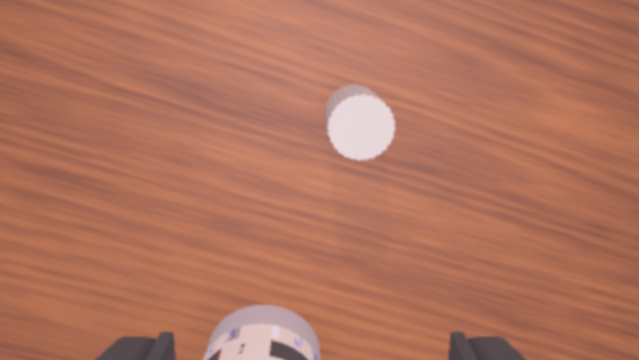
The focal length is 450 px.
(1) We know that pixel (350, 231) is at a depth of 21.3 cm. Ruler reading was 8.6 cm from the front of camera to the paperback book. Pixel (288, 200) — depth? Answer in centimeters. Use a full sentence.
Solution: The z-distance from the camera to pixel (288, 200) is 20.7 cm.
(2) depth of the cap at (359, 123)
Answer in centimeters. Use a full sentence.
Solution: The distance between the lens and the cap at (359, 123) is 16.4 cm.
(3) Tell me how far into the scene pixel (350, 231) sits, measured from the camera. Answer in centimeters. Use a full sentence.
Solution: Relative to the camera, pixel (350, 231) sits at a depth of 21.3 cm.
